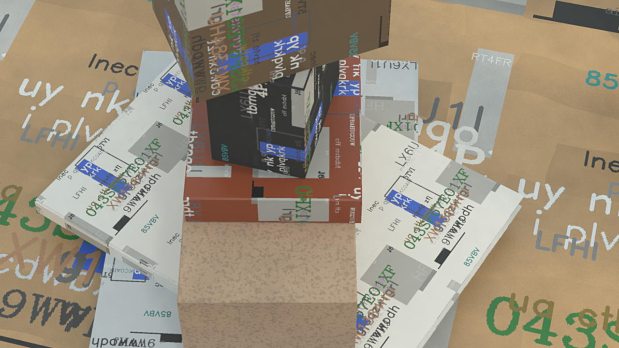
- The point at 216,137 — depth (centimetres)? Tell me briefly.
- The depth of the point at 216,137 is 64.4 cm.
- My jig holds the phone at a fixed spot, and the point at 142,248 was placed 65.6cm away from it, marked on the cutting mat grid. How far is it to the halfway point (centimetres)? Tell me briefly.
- Going by the figure you gave, it's 32.8 cm.
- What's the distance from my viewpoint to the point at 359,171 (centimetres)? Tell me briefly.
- The point at 359,171 sits 60.4 cm from the camera.
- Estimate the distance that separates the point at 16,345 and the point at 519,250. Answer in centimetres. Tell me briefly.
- The 3D distance between the point at 16,345 and the point at 519,250 comes to 25.8 cm.
